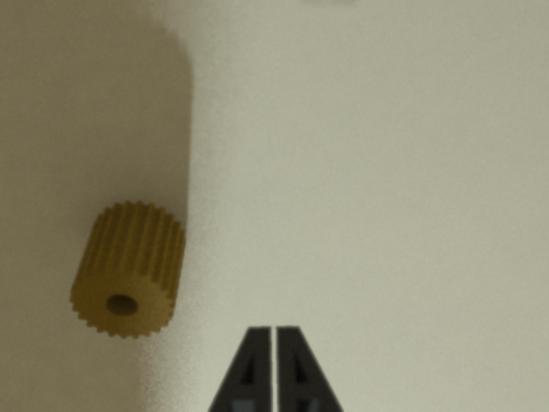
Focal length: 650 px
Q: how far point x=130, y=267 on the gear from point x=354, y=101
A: 0.058 meters
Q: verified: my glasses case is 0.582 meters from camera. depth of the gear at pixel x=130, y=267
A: 0.137 meters
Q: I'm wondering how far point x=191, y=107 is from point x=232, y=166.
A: 0.017 meters
